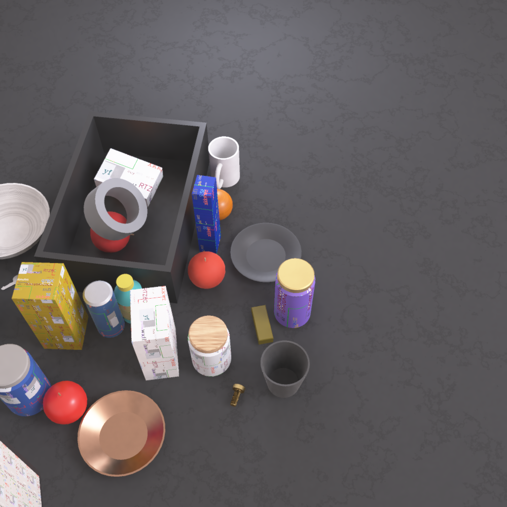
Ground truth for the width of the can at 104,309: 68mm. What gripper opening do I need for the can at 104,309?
68mm.

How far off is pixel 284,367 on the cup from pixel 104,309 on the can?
464mm.

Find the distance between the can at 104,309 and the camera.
1541mm.

